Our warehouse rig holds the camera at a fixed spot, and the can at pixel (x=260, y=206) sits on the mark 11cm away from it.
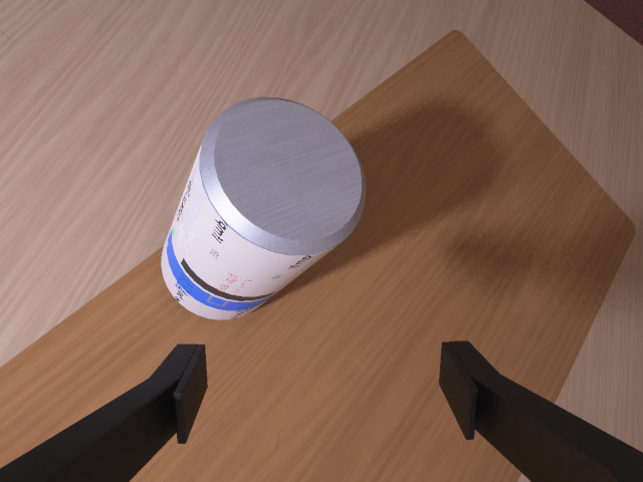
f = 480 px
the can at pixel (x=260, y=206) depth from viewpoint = 11cm.
